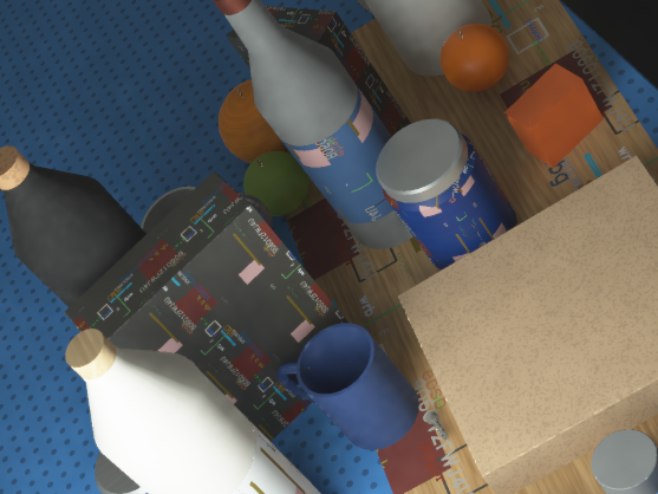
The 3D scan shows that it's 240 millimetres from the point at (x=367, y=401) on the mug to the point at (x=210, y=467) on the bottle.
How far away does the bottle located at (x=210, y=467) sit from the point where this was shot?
1482 millimetres.
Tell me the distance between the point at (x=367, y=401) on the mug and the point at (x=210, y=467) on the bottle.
240 millimetres.
